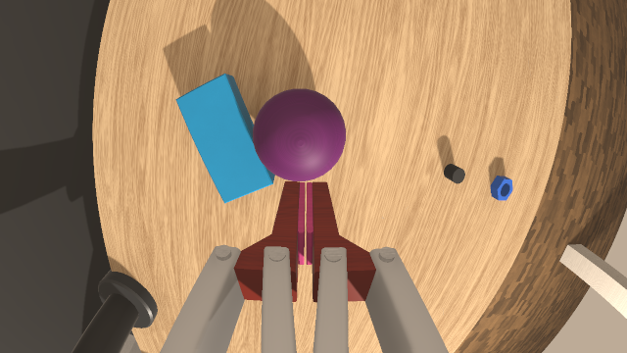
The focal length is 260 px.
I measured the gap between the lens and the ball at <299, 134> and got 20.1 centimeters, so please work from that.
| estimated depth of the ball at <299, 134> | 20.1 centimeters |
